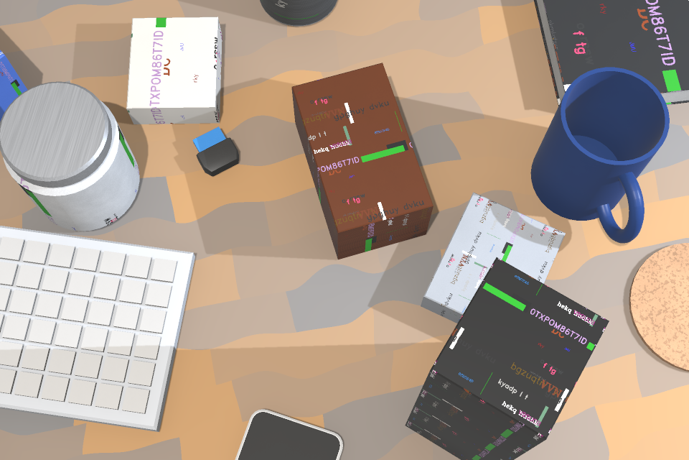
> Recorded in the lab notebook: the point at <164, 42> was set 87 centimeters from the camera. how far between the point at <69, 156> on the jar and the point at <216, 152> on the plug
15 centimeters
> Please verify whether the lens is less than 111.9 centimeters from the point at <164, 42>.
yes
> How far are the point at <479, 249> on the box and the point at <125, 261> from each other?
30.2 centimeters
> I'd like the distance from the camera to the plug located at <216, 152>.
85.5 centimeters
